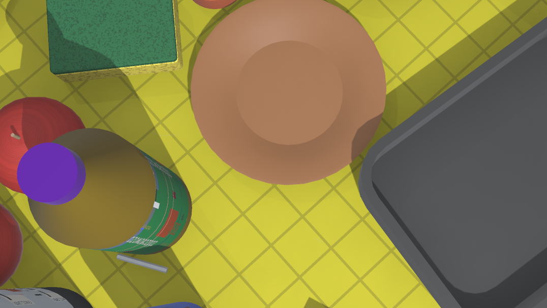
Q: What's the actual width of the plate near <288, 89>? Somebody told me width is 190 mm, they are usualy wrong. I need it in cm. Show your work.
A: Distance ≈ 56.4 cm
Opposite edges: (220, 157), (356, 21)
Apparent size = √((356 - 220)² + (157 - 21)²) = 192 px
Focal length ≈ 730 px
True size = distance × apparent size / focal length = 56.4 × 192 / 730 = 14.8 cm
